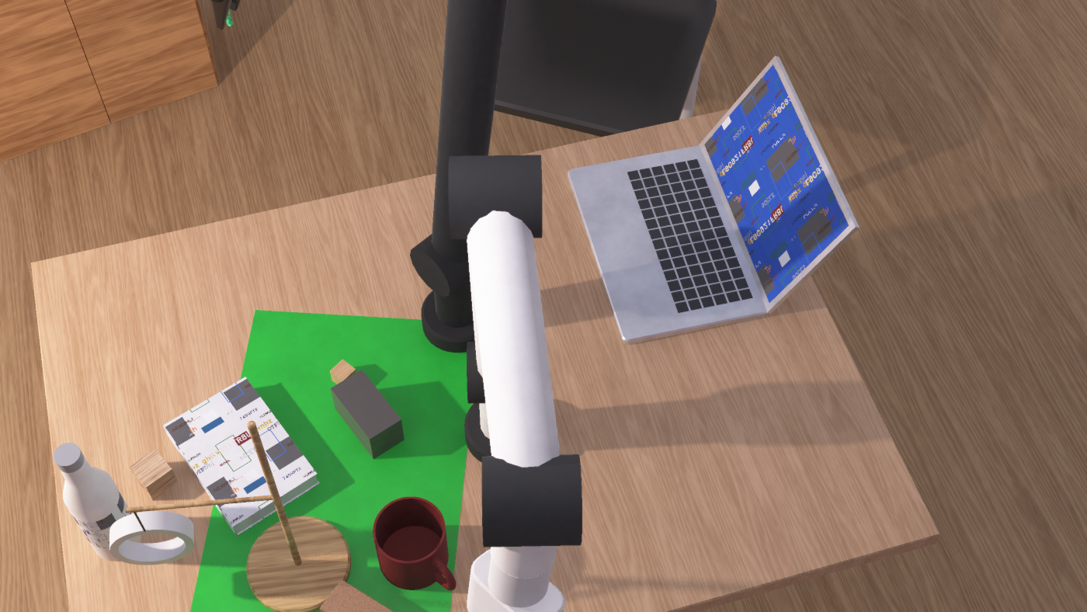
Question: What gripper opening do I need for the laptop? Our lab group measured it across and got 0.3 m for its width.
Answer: 0.3 m.

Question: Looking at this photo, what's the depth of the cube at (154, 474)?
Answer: 1.46 m.

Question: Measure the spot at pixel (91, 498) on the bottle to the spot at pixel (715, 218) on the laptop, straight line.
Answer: 0.81 m.

